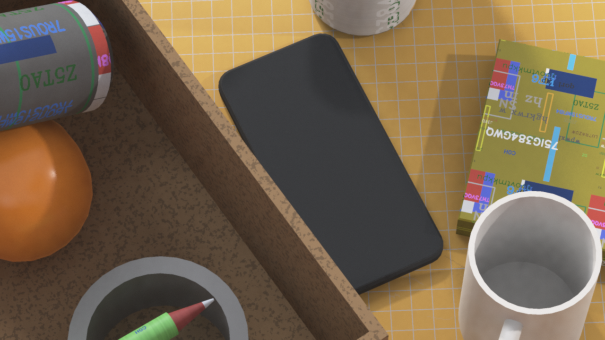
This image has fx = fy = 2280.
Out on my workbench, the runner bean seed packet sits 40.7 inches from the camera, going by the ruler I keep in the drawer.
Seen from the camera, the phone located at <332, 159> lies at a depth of 50.8 inches.
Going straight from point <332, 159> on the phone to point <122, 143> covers 4.8 inches.
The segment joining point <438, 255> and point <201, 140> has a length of 6 inches.
